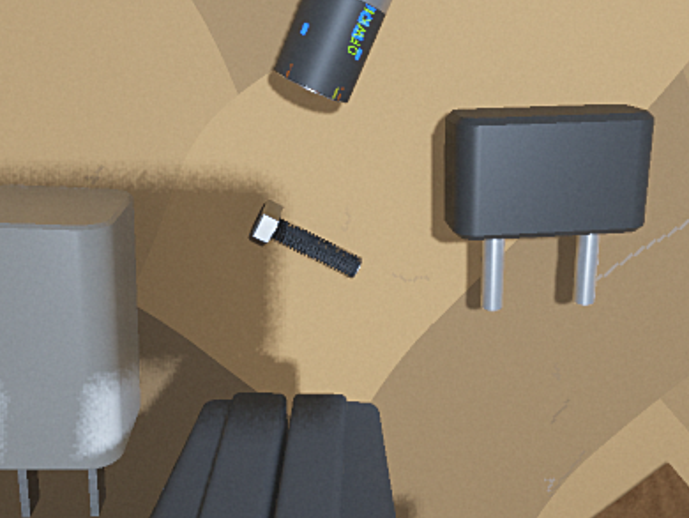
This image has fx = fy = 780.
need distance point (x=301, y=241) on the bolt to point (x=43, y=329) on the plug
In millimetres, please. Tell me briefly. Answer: ~48 mm
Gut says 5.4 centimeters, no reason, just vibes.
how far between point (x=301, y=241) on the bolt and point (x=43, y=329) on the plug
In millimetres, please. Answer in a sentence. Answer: That's roughly 48 mm.
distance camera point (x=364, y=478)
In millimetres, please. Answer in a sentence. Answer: It's about 87 mm away.
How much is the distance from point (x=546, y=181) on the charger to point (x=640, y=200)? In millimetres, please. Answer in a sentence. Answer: It's about 19 mm.
